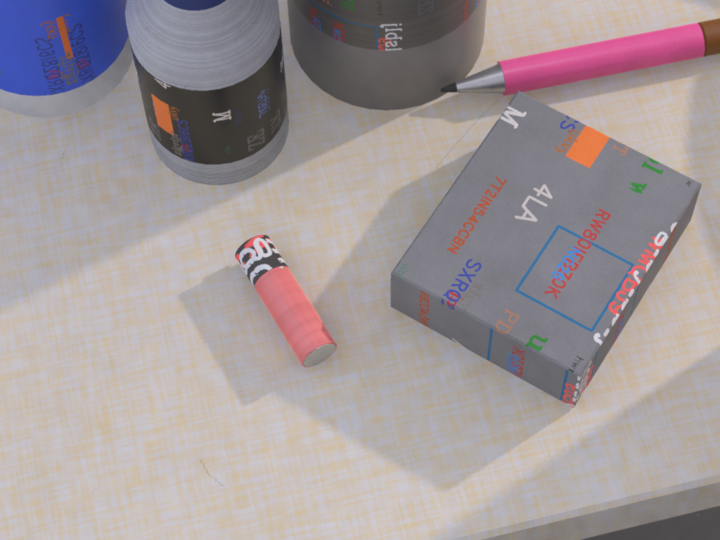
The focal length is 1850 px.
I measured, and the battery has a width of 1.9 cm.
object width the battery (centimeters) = 1.9
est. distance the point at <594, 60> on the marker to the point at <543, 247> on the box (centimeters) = 12.7
